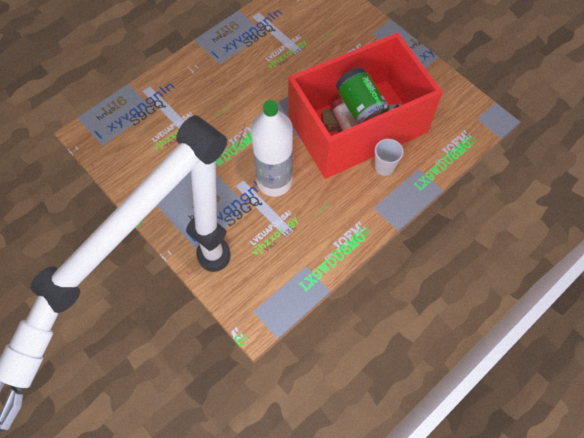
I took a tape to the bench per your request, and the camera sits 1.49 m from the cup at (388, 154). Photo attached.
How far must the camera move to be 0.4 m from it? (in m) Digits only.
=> 1.09
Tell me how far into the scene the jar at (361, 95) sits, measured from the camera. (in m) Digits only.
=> 1.38
